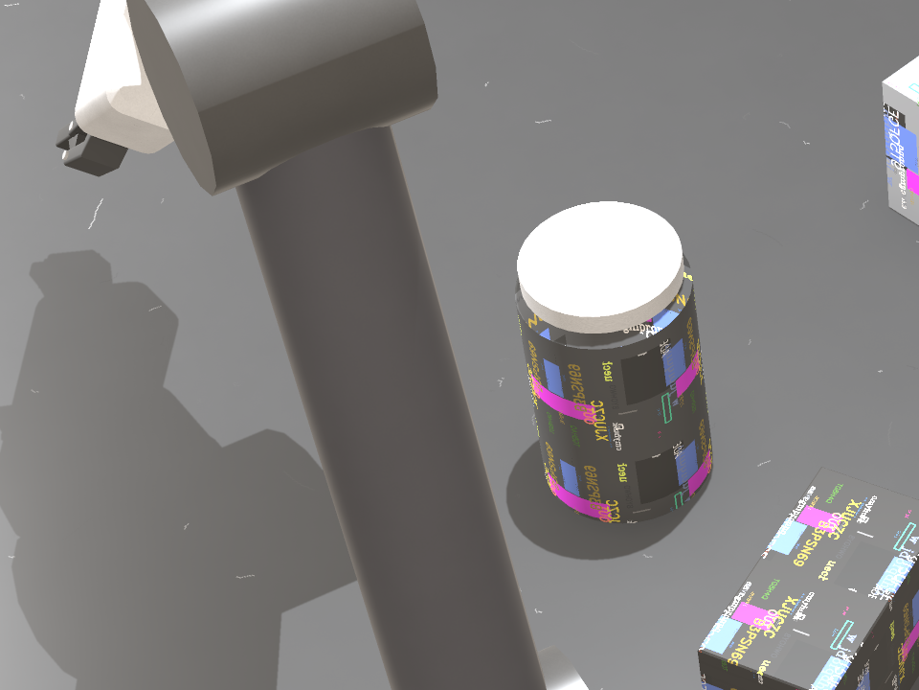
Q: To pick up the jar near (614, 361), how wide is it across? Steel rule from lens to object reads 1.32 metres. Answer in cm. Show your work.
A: Depth ≈ 132.0 cm (given)
Opposite edges: (527, 372), (699, 352)
Apparent span = √((699 - 527)² + (372 - 352)²) = 173 px
Focal length ≈ 3230 px
Real span = depth · apparent span / focal length = 132.0 · 173 / 3230 = 7.1 cm
